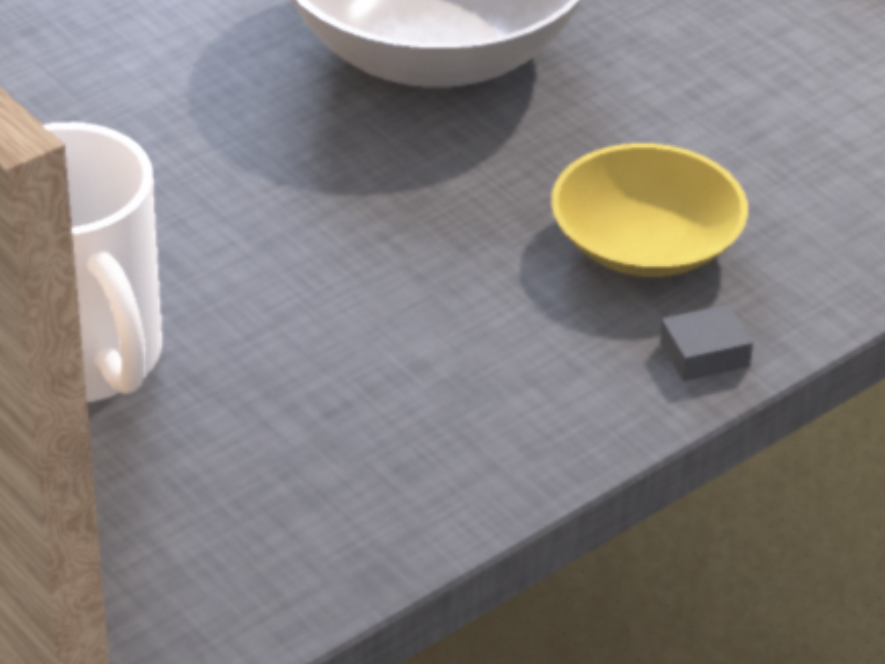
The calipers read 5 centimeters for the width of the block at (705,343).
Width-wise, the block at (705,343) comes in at 5 centimeters.
